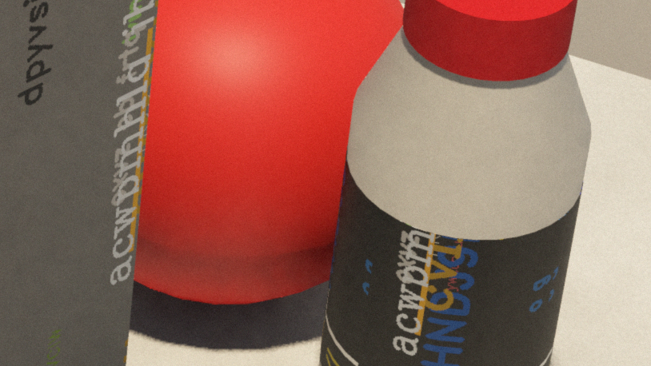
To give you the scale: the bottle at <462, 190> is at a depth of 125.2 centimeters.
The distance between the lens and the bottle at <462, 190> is 125.2 centimeters.
